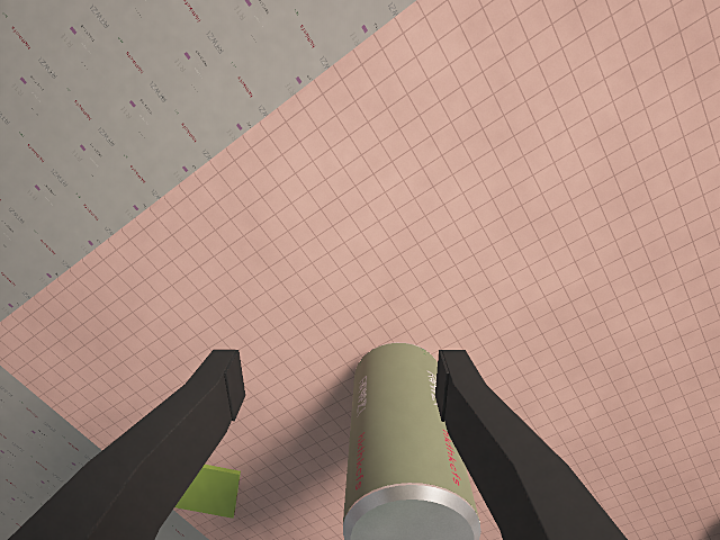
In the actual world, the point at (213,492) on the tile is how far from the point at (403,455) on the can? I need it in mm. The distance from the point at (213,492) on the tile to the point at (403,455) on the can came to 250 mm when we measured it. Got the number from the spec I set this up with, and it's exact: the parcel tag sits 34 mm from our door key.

250 millimeters

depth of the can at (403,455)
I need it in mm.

185 millimeters

